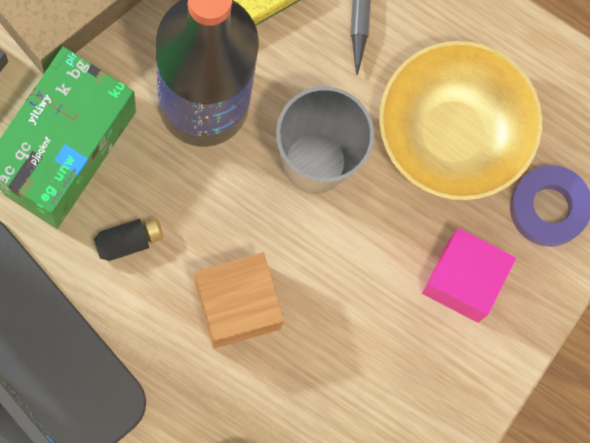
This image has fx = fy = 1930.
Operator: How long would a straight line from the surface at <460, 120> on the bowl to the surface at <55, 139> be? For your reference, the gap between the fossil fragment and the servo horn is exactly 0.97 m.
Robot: around 0.34 m
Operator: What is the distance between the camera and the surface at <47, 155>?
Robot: around 1.51 m
